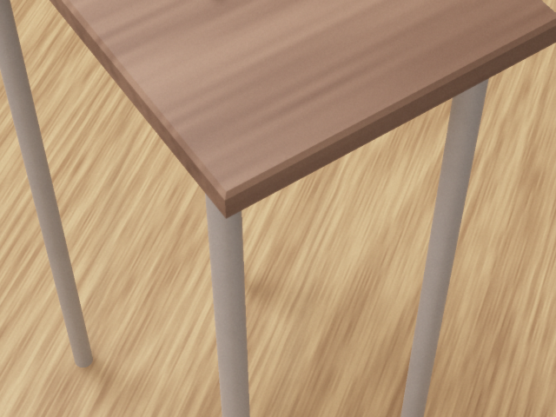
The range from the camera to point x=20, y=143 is 0.418 m.
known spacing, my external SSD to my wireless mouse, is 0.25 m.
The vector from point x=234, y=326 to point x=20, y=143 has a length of 0.141 m.
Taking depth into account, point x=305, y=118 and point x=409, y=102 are 0.022 m apart.
